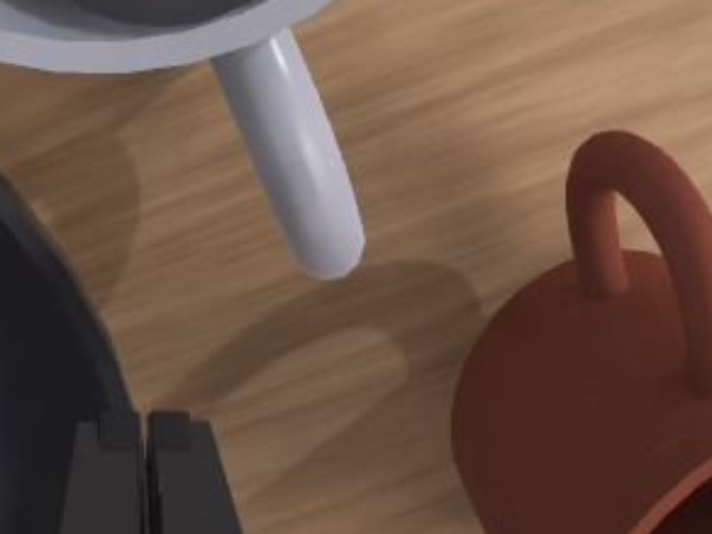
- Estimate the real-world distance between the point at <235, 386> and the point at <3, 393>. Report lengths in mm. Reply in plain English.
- Around 52 mm, point to point.
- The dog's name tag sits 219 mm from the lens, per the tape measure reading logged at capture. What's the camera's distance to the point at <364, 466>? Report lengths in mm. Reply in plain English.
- The depth is 200 mm.
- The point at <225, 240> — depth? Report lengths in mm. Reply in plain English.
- 179 mm or so.
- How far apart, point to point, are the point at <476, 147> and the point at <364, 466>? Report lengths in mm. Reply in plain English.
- About 78 mm apart.
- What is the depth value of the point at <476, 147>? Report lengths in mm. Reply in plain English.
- It's 182 mm away.
